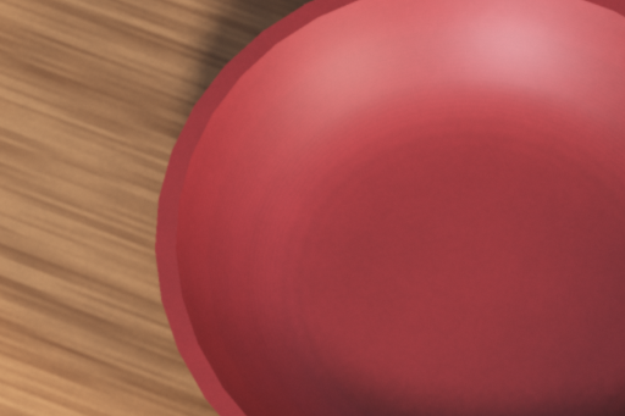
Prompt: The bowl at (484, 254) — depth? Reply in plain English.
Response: The camera is 20 in from the bowl at (484, 254).

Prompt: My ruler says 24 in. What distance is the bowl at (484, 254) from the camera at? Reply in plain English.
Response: 24 in, going by the figure you gave.

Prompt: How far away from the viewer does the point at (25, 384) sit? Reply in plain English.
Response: That's 23.6 in.

